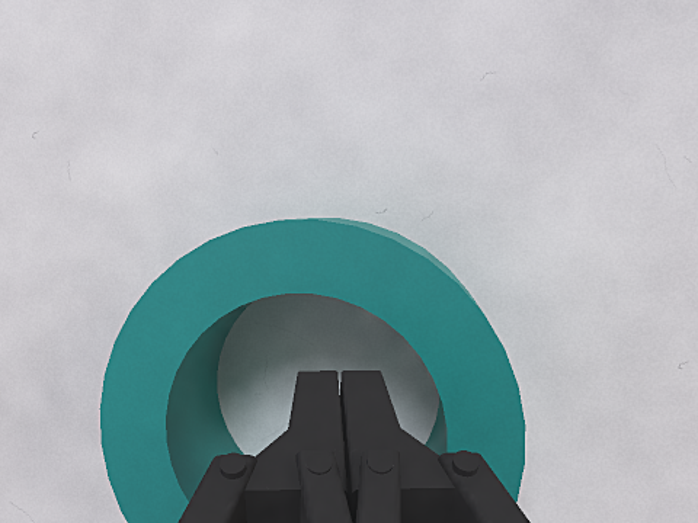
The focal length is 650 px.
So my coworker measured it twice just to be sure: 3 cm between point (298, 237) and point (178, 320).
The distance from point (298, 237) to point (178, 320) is 3 cm.
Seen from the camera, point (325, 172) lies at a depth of 16.1 cm.
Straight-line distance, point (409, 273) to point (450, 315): 1.1 cm.
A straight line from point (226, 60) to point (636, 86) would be 9.6 cm long.
